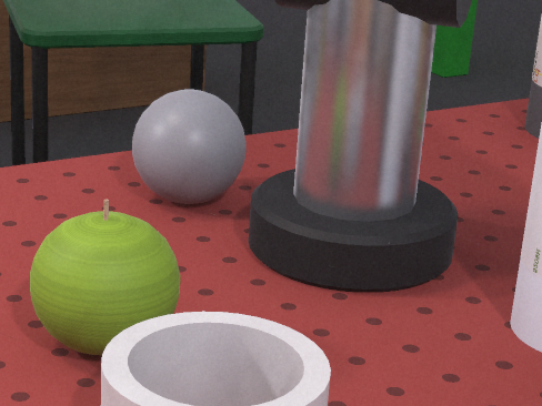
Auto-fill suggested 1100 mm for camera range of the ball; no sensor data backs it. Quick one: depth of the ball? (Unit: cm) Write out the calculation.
Actual size ≈ 7.2 cm
Endpoints: (138, 171), (239, 121)
Size in pixels = √((239 - 138)² + (171 - 121)²) = 113 px
Focal length ≈ 1290 px
Depth = focal length · actual size / size in pixels = 1290 · 7.2 / 113 = 82.2 cm
